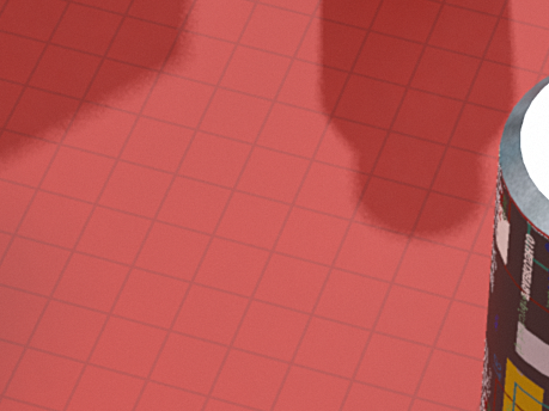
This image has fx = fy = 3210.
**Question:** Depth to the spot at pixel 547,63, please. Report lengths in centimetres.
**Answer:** 81.1 cm.

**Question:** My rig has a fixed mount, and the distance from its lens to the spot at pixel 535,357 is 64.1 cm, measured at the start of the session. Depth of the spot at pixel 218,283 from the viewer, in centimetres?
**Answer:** 76.7 cm.

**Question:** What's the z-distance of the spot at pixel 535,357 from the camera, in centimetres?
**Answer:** 64.1 cm.

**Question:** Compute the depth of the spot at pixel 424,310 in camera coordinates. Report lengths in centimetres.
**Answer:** 76.2 cm.

